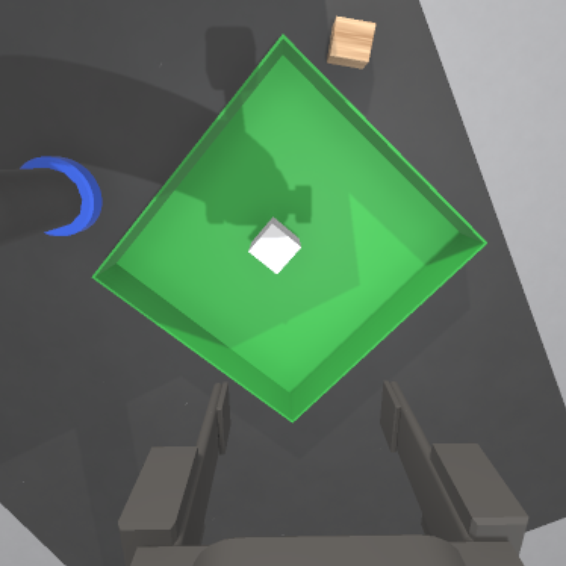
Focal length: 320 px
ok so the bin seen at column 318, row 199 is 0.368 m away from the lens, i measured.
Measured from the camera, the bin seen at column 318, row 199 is 0.368 m away.
